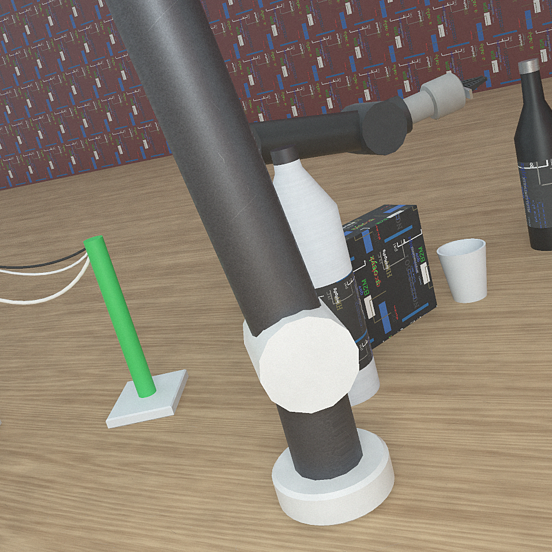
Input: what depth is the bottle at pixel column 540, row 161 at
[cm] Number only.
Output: 107.7
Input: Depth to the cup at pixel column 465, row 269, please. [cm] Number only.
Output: 99.1
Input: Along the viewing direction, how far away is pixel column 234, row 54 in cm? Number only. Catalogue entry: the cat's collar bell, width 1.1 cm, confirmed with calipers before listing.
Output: 372.9
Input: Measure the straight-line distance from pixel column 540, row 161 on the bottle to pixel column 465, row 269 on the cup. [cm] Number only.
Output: 23.6
